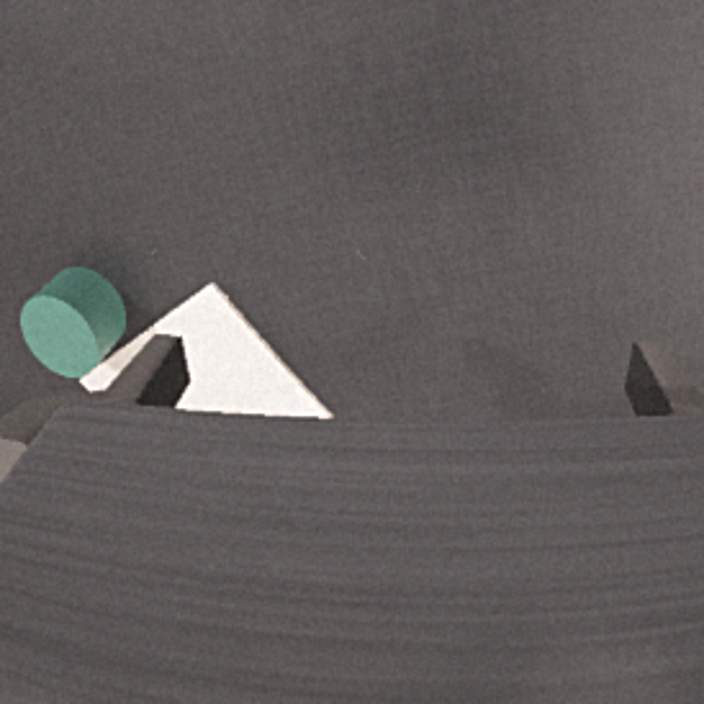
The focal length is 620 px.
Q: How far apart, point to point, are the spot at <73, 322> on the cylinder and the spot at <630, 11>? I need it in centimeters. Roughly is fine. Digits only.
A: 22
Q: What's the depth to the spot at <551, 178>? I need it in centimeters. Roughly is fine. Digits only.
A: 19
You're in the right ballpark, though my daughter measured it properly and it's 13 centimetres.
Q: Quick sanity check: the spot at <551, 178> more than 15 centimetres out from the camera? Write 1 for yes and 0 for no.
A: 0
